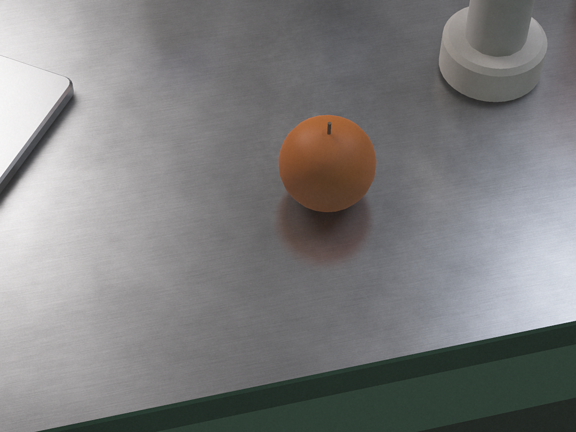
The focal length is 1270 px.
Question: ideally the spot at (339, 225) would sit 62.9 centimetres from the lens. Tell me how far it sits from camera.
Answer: 88.4 centimetres

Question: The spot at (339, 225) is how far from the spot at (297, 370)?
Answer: 12.1 centimetres

